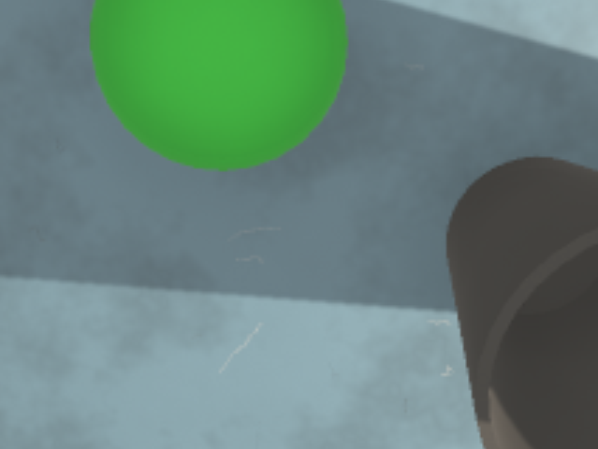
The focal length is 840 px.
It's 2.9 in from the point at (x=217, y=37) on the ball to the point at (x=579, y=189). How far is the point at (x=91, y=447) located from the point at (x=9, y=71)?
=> 4.1 in
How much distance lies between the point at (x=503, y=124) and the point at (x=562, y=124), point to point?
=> 0.6 in
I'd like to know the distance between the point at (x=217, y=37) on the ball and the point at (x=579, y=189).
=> Straight line: 2.9 in.
